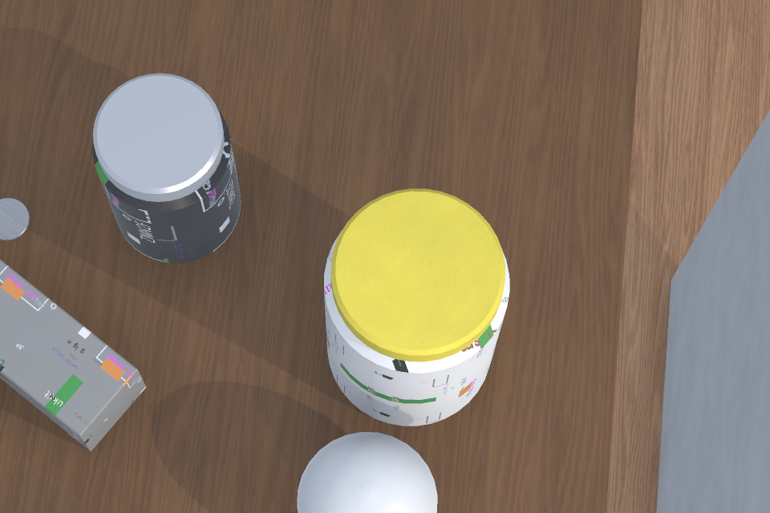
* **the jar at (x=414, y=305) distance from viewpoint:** 78.7 cm
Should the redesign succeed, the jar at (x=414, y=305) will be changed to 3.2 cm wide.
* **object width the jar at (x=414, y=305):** 8 cm
